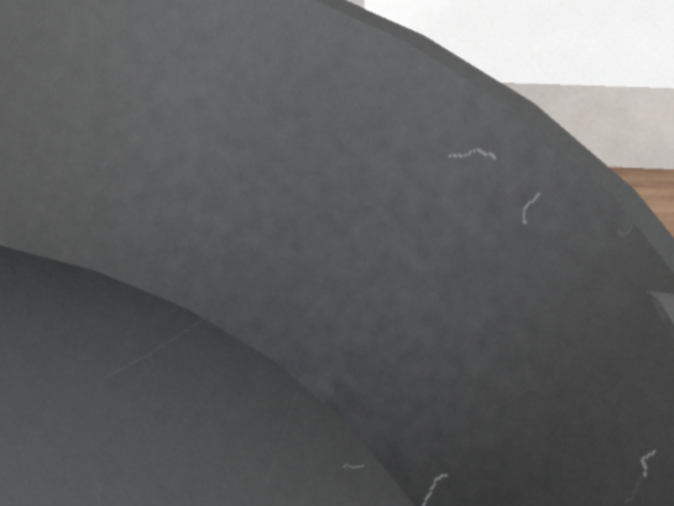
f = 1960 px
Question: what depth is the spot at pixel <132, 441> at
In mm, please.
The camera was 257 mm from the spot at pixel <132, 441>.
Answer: 257 mm

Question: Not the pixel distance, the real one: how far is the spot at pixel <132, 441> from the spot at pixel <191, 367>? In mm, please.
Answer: About 17 mm

